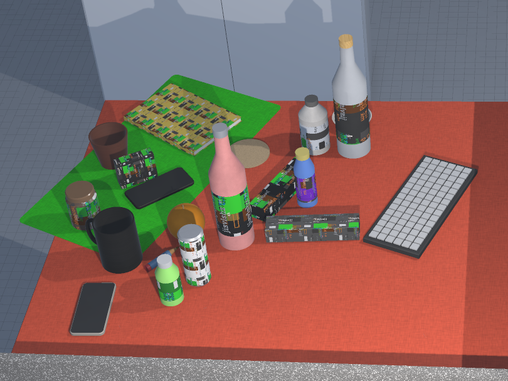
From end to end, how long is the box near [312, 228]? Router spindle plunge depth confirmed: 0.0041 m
Roughly 0.2 m.

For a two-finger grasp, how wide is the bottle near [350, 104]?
0.07 m

